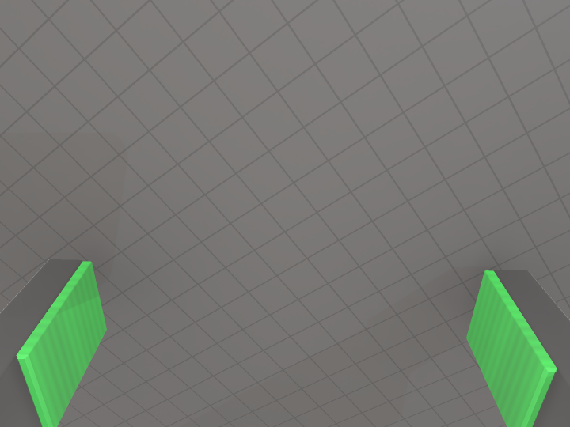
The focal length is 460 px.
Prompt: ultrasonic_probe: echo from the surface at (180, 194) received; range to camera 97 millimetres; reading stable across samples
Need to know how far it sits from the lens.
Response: 97 millimetres

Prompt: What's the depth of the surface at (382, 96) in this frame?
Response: 85 millimetres

